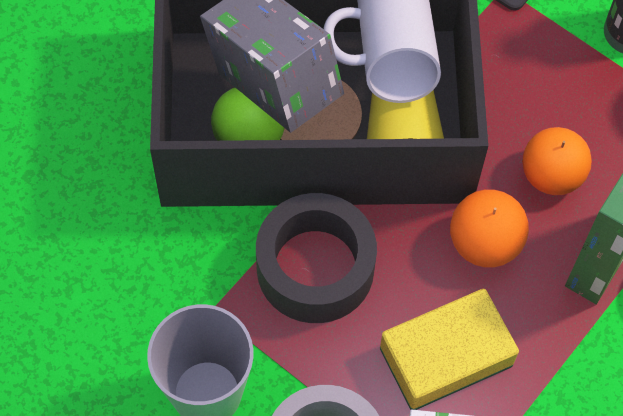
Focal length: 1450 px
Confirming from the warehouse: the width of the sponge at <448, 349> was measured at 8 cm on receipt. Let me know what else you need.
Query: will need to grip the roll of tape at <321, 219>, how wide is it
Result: 12 cm wide.
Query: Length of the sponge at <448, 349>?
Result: 12 cm.
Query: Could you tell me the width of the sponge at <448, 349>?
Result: 8 cm wide.
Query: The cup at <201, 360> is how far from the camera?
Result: It's 140 cm away.
